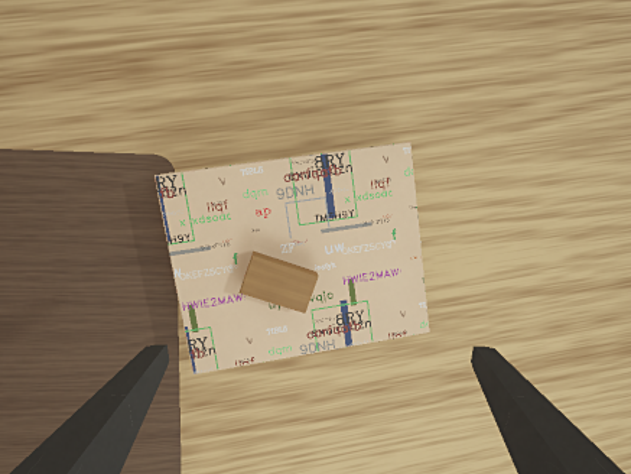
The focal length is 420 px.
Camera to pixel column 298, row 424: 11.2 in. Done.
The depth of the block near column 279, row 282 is 8.8 in.
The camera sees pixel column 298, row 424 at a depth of 11.2 in.
